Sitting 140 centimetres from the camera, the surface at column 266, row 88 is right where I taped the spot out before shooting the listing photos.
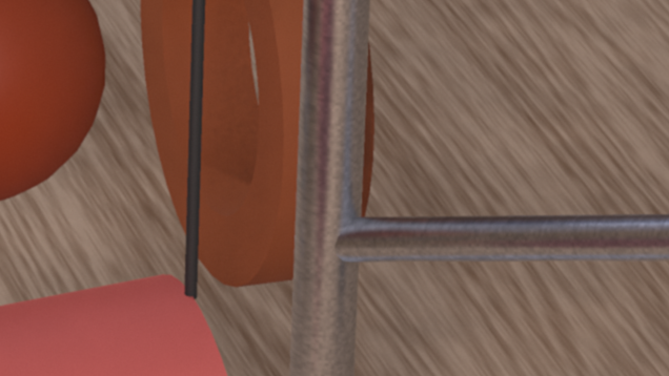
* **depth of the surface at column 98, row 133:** 192 centimetres
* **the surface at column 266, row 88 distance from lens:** 140 centimetres
